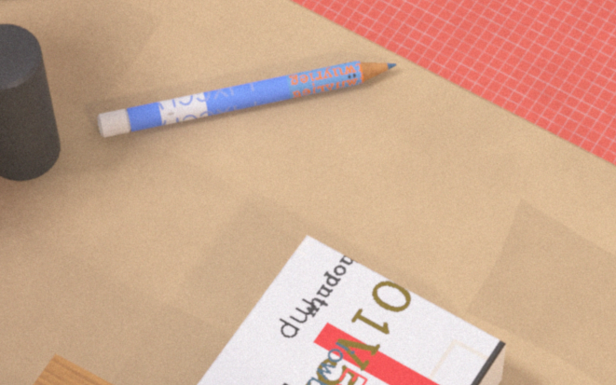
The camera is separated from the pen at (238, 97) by 79.9 cm.
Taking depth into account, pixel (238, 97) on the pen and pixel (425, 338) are 13 cm apart.
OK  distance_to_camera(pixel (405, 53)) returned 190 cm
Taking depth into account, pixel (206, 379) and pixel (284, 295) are 4.1 cm apart.
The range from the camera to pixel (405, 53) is 190 cm.
